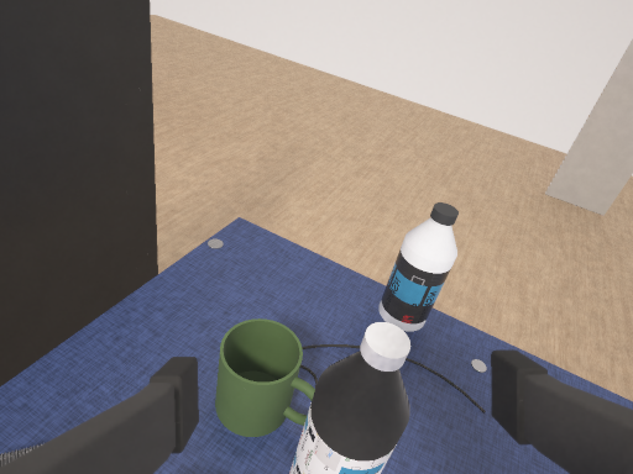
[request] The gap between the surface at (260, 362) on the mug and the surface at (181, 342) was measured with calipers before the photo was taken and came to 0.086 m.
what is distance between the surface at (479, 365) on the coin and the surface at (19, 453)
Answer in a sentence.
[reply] Taking depth into account, the surface at (479, 365) on the coin and the surface at (19, 453) are 0.428 m apart.
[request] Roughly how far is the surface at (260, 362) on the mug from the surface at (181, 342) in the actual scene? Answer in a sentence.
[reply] The segment joining the surface at (260, 362) on the mug and the surface at (181, 342) has a length of 0.086 m.
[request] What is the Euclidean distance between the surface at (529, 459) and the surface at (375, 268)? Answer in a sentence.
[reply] The surface at (529, 459) and the surface at (375, 268) are 1.5 m apart.
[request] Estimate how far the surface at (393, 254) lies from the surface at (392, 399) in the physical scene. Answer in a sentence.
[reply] The 3D distance between the surface at (392, 399) and the surface at (393, 254) comes to 1.788 m.
